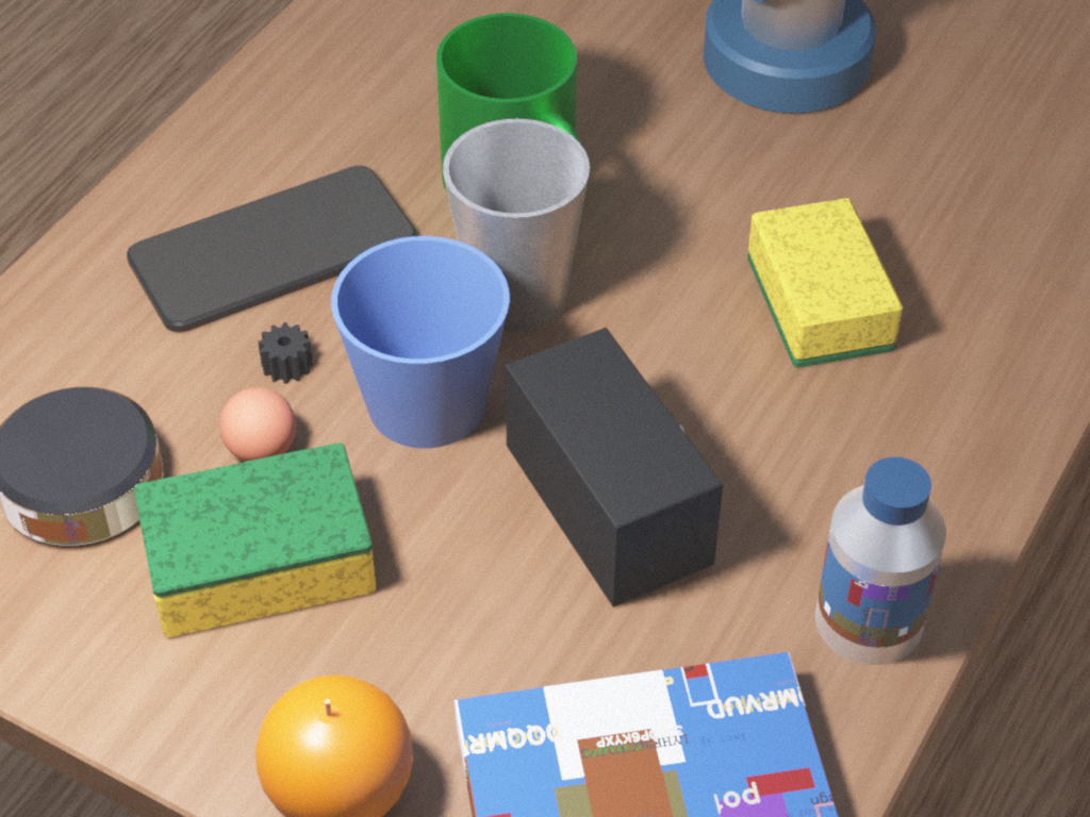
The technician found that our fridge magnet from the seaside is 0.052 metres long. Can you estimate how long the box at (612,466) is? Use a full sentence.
Along its longest axis, the box at (612,466) measures 0.136 metres.

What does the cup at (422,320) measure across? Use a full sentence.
The cup at (422,320) measures 0.084 metres across.

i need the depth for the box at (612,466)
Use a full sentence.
In camera coordinates, the box at (612,466) has a depth of 0.986 metres.

